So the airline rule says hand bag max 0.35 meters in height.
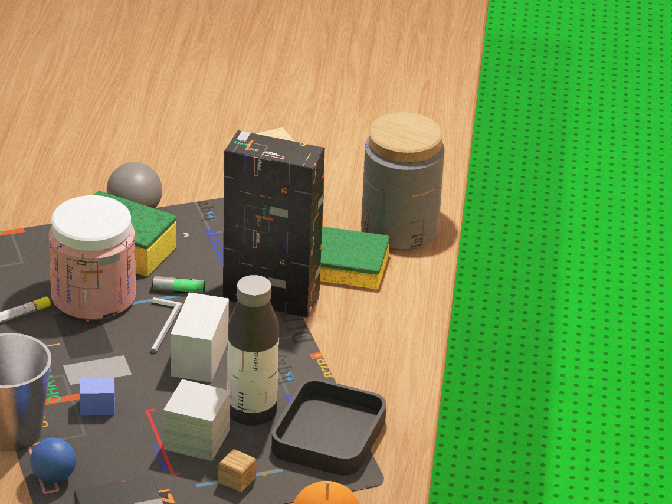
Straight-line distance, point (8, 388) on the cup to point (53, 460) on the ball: 0.07 meters.
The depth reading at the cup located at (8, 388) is 2.06 meters.
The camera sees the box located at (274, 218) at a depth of 2.24 meters.
